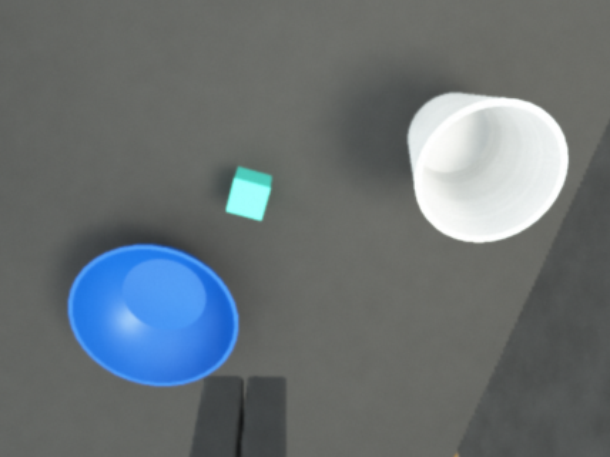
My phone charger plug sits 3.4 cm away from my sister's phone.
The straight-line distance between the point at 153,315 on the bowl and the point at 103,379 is 9.2 cm.
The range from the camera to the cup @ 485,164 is 36.9 cm.
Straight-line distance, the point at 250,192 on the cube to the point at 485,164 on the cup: 16.6 cm.
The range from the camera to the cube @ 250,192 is 36.4 cm.
